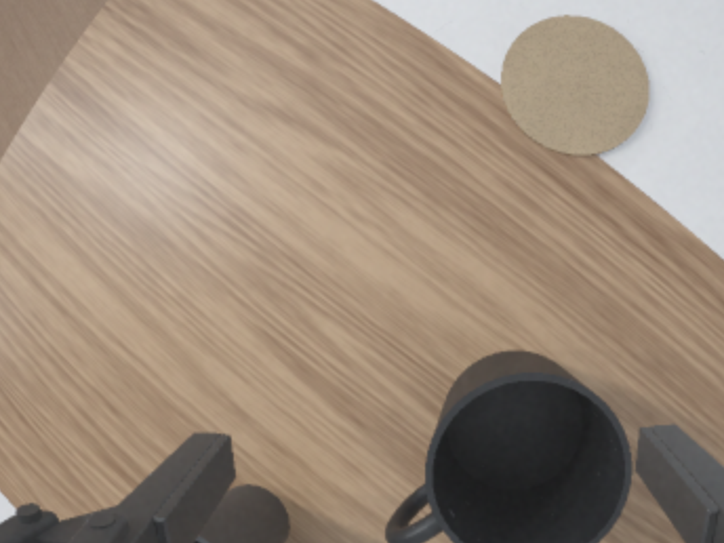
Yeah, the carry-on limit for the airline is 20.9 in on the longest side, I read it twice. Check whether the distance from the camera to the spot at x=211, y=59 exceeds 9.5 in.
Yes.
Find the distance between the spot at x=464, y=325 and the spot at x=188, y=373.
About 6.7 in.
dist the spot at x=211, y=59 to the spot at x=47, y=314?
About 8 in.
